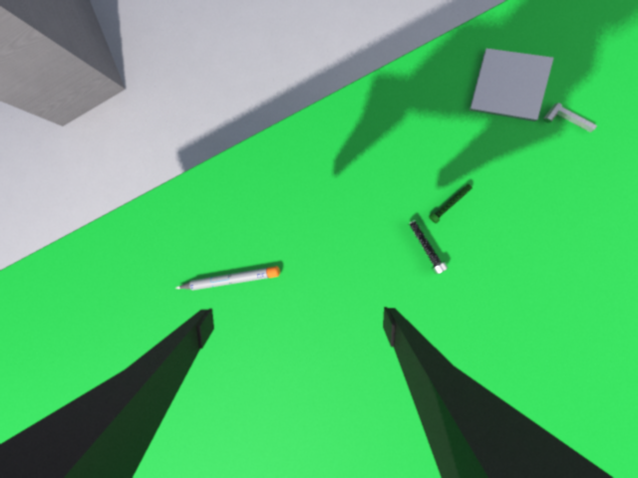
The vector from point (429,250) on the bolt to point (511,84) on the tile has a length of 15.3 centimeters.
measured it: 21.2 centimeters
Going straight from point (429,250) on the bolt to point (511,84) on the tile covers 21.2 centimeters.
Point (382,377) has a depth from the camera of 36.2 centimeters.
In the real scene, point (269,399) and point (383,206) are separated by 28.1 centimeters, point to point.
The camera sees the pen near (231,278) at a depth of 38.4 centimeters.
